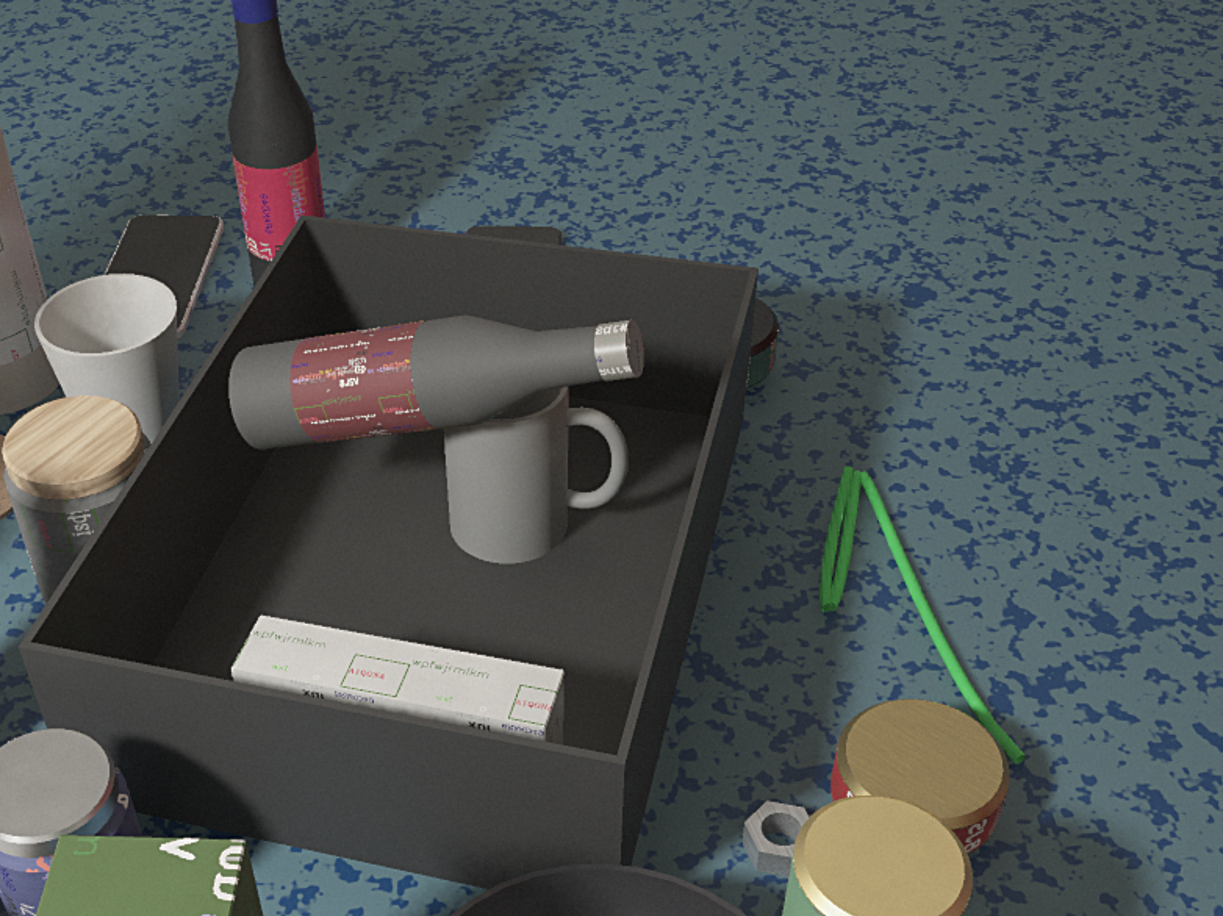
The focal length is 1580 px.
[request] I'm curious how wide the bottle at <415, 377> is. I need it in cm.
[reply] 5.7cm
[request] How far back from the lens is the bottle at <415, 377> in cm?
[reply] 84.8cm
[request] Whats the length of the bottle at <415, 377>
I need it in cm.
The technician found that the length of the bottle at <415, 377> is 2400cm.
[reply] 2400cm can't be right. It looks like about 23.6cm.
